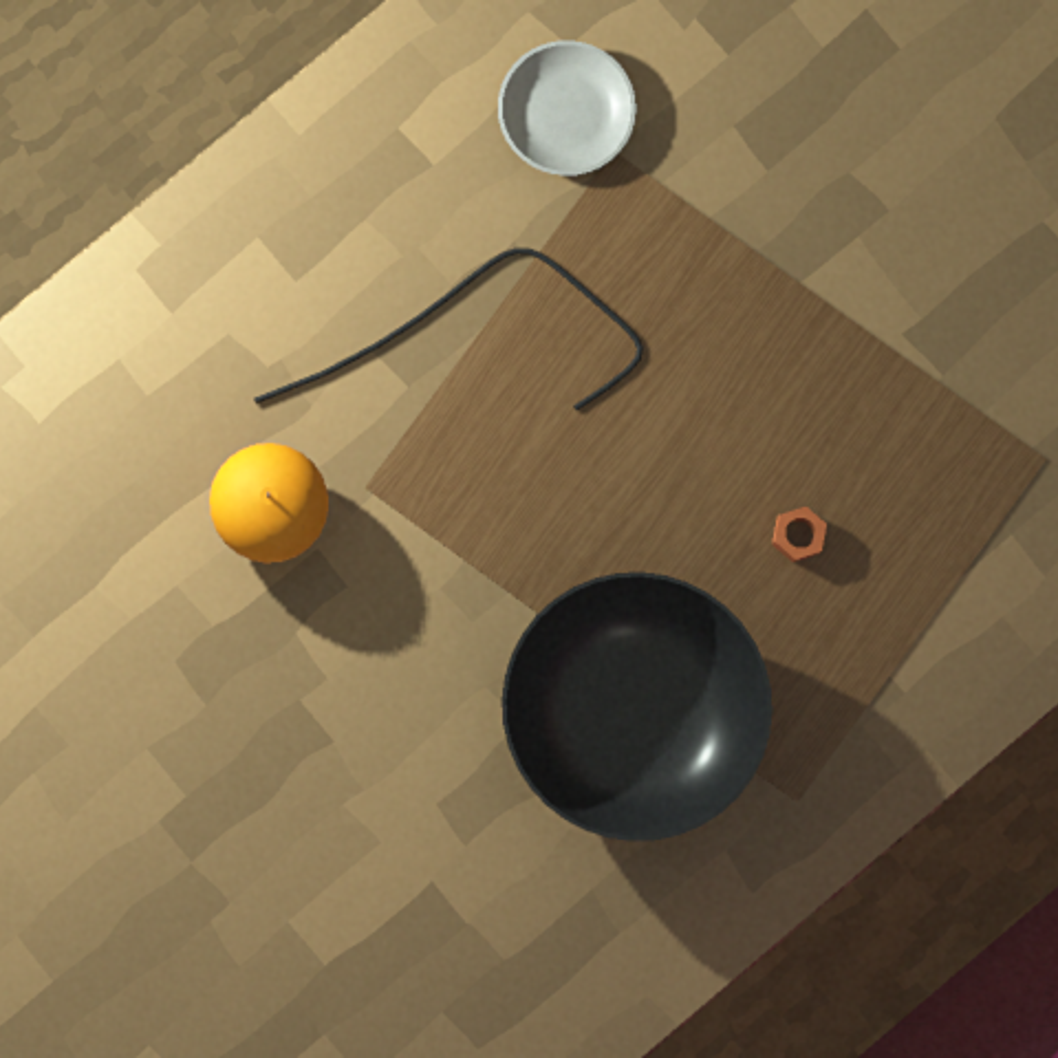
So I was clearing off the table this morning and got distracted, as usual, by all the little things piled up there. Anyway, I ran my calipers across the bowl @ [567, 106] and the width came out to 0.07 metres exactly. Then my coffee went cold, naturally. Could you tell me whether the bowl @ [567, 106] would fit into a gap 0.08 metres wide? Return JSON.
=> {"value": true}
